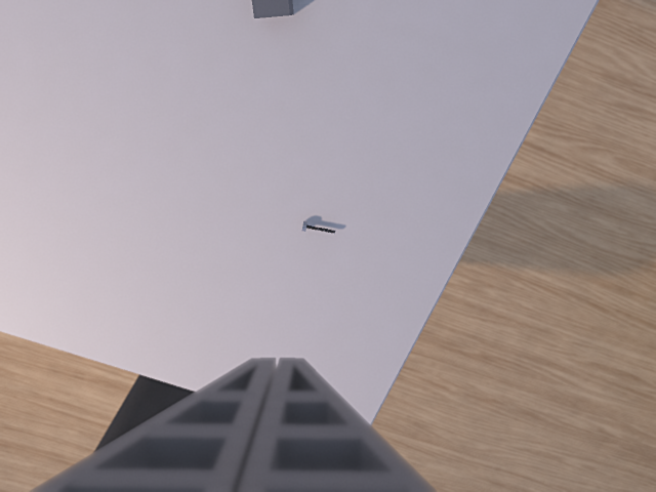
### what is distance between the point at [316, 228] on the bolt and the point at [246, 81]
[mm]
approximately 107 mm

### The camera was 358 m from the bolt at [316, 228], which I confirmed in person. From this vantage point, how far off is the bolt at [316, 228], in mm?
That 358 m doesn't fit this picture. I'd estimate 358 mm.

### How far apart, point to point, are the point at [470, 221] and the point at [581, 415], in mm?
approximately 1258 mm

